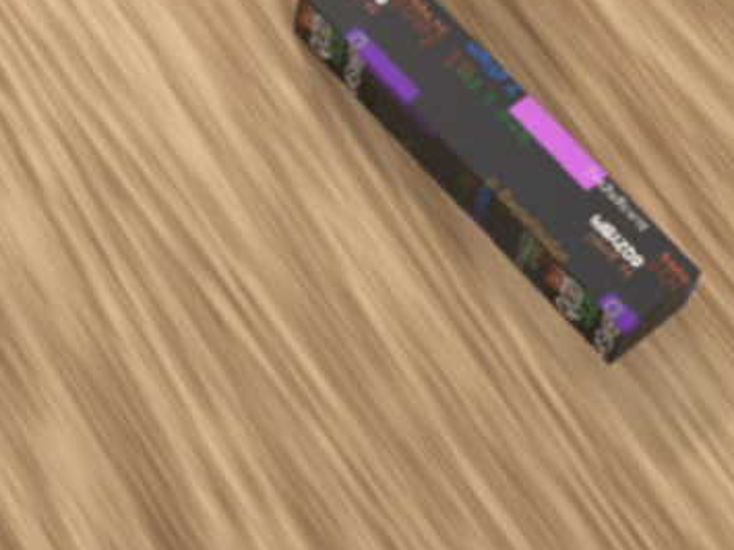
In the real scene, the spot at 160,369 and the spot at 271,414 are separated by 5.1 centimetres, point to point.
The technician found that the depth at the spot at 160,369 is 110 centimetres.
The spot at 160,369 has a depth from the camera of 110 centimetres.
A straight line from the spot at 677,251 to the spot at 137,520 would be 24.3 centimetres long.
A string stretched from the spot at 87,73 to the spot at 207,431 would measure 17.1 centimetres.
